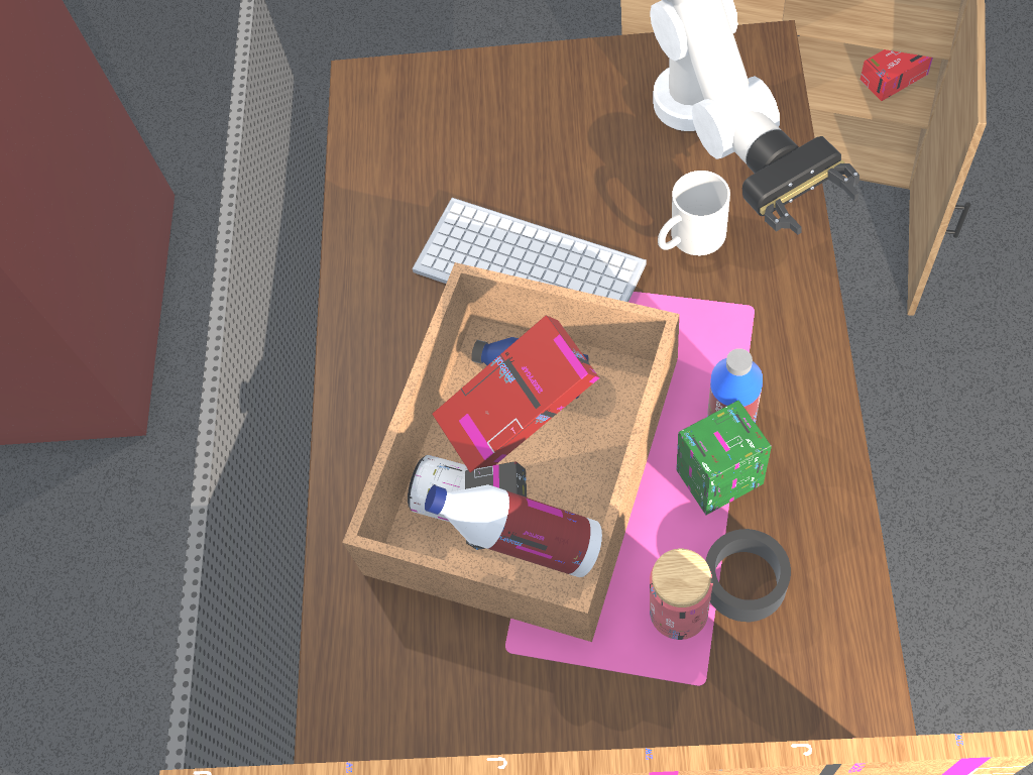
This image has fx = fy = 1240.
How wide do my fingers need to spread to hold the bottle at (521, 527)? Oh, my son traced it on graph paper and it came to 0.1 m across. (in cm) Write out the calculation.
True size = 10.0 cm (your figure)
There's nothing to calculate: the width is 10.0 cm.
